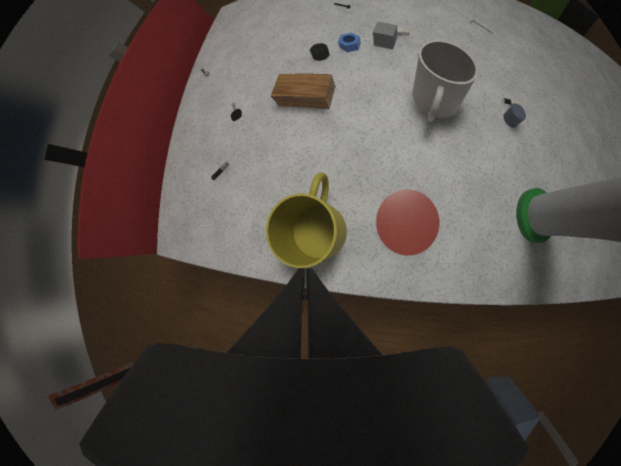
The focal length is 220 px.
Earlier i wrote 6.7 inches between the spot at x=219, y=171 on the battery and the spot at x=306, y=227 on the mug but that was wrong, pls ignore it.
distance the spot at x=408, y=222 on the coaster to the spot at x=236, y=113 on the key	15 inches
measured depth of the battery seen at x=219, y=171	15.5 inches
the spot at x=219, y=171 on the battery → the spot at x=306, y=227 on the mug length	8 inches
